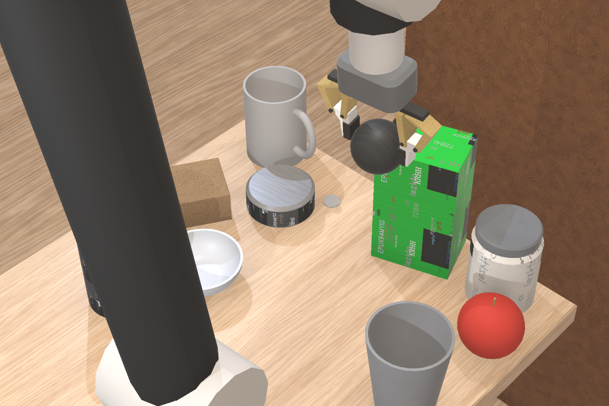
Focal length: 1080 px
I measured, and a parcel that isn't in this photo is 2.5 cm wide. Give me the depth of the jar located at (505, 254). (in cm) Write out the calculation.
Physical span: about 7.4 cm
Endpoints: (469, 250), (540, 263)
Span in the image = sqrt((540 - 469)^2 + (263 - 250)^2) = 72 px
Depth = focal length * physical span / span in the image = 1080 * 7.4 / 72 = 111.0 cm
